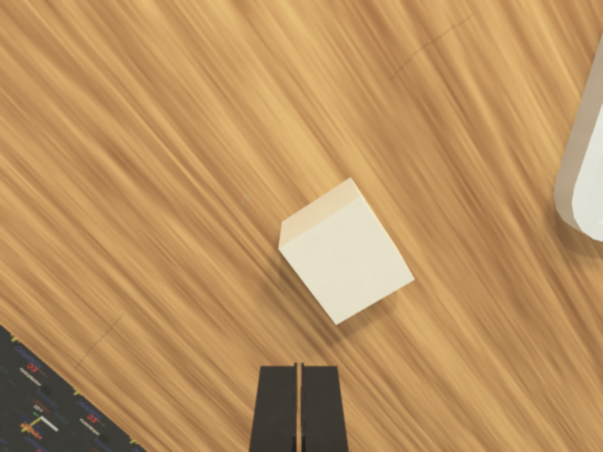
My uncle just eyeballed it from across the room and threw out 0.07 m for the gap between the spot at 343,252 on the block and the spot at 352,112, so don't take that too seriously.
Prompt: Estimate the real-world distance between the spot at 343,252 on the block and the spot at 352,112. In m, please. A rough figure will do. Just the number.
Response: 0.06

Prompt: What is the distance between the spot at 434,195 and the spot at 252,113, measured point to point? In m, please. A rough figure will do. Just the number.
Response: 0.09

